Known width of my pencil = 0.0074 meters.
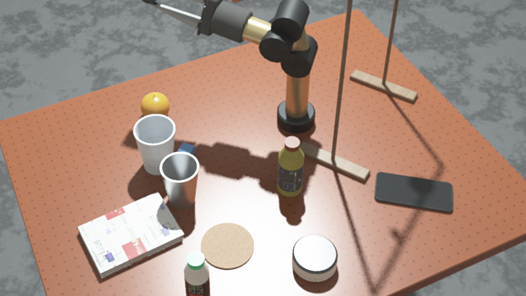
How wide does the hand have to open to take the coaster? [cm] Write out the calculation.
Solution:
Depth ≈ 147.3 cm
Edges: (200, 245), (254, 245)
Size in the image = 254 − 200 = 54 px
Focal length ≈ 760 px
Actual size = depth × size in the image / focal length = 147.3 × 54 / 760 = 10.5 cm
